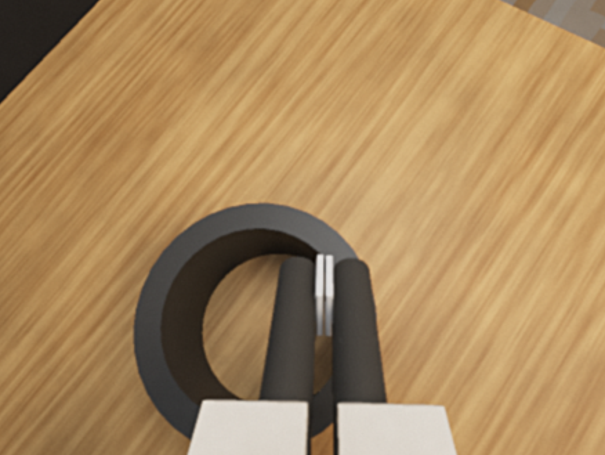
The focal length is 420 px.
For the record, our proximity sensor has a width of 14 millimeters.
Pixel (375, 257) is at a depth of 215 millimeters.
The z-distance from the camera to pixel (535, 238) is 207 millimeters.
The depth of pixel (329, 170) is 233 millimeters.
